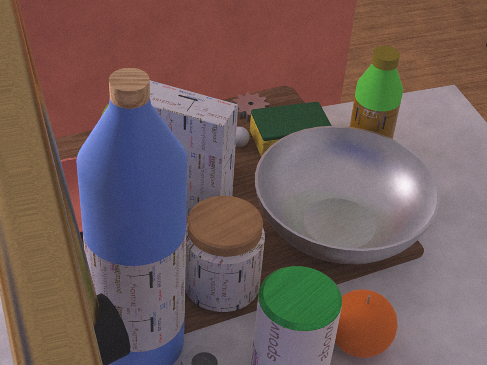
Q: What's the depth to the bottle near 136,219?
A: Approx. 27.6in.
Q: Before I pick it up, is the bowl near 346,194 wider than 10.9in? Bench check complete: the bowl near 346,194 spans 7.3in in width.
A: No.
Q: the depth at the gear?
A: Approx. 42.6in.
